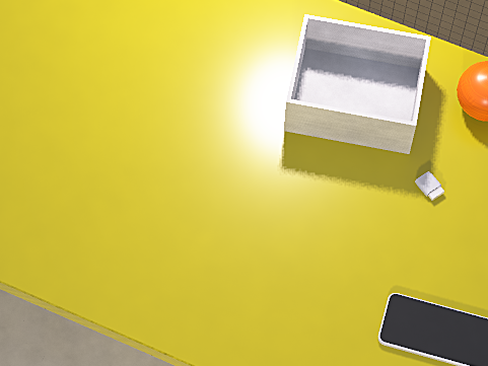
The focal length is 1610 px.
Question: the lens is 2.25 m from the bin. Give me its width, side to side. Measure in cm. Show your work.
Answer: Distance from the camera: about 225.0 cm (from the question)
Opposite edges: (292, 72), (420, 95)
Apparent size = sqrt((420 - 292)^2 + (95 - 72)^2) = 130 px
Real size = distance from the camera * apparent size / focal length = 225.0 * 130 / 1610 = 18.2 cm
